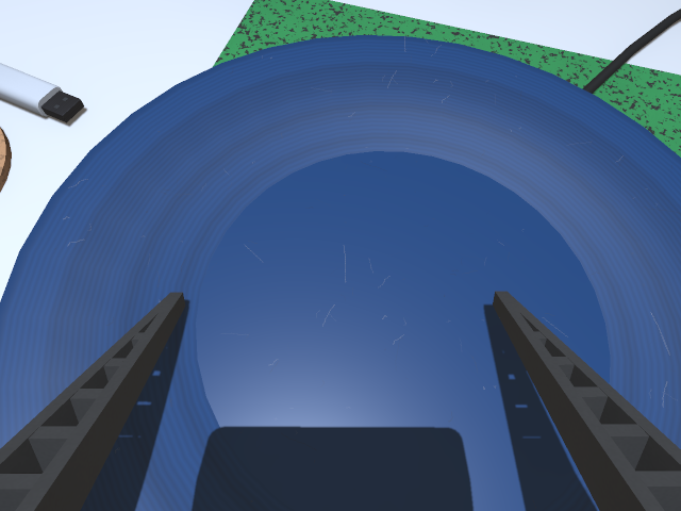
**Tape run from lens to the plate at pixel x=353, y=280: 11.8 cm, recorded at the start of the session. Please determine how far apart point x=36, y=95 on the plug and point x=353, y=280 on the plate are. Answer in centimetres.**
about 11.8 cm

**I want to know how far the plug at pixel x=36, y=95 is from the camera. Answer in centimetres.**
about 14 cm

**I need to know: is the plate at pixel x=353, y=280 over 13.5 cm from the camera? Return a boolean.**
false

